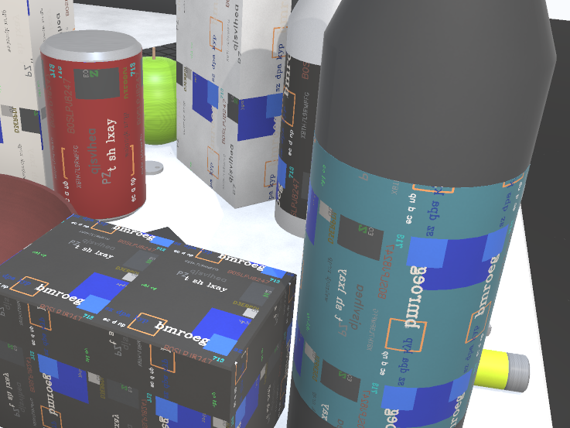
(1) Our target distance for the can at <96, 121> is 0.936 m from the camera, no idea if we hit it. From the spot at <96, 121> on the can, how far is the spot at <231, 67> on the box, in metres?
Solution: 0.099 m
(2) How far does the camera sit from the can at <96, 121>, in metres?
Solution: 0.434 m
